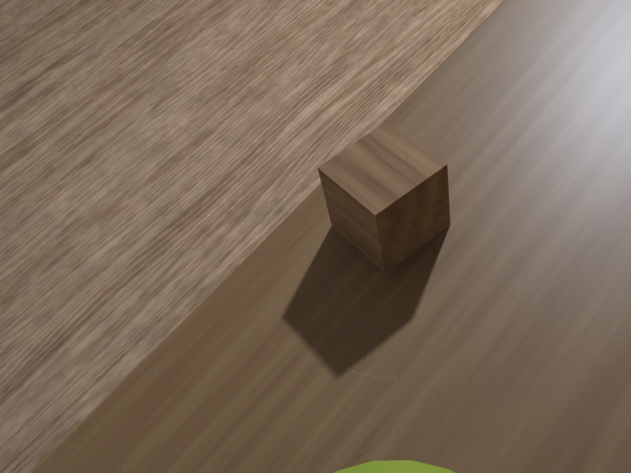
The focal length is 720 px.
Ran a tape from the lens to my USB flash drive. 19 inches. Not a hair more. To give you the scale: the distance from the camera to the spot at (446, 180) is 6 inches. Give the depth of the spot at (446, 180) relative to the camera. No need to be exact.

6 inches

